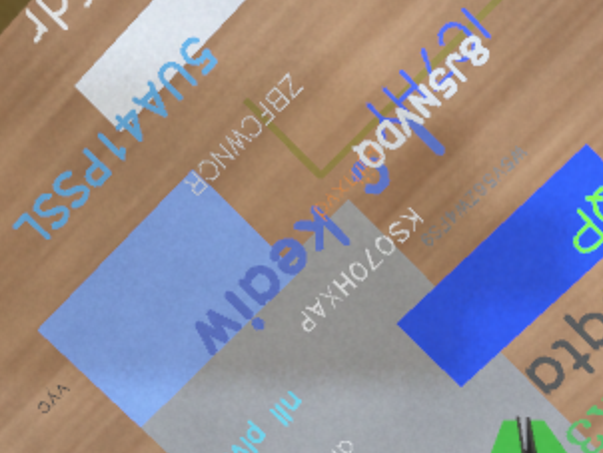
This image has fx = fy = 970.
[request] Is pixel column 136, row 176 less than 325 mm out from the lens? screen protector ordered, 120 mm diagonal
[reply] yes
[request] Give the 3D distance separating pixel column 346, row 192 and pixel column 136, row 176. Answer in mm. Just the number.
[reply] 44
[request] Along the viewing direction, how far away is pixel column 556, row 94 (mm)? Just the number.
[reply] 194
